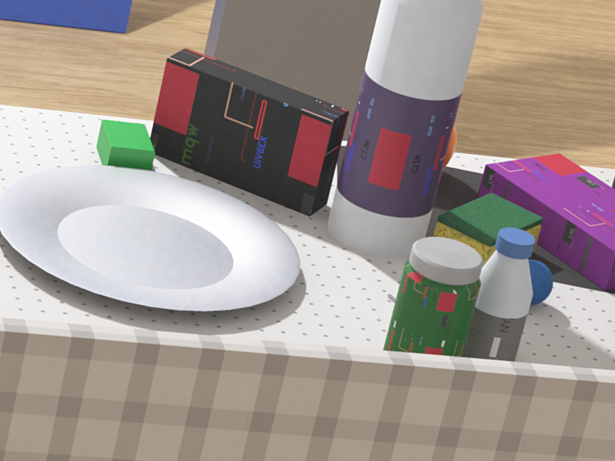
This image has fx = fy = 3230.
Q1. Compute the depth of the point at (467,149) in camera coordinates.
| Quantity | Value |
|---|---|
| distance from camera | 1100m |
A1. About 4.95m, going by the photo. Is 1100m a typo?

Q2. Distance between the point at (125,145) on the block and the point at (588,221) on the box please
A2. about 0.42m

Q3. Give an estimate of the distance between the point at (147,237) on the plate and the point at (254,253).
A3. about 0.09m

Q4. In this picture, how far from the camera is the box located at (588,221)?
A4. about 2.92m

